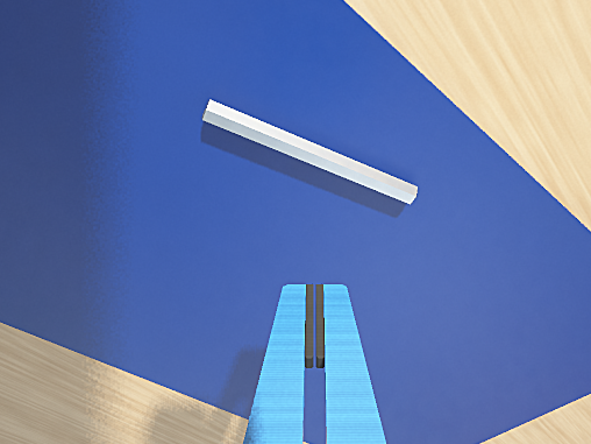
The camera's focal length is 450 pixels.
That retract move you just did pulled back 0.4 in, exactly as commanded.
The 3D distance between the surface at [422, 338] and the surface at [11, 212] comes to 7.8 in.
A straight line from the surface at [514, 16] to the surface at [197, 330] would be 7.7 in long.
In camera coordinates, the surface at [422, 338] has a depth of 9.2 in.
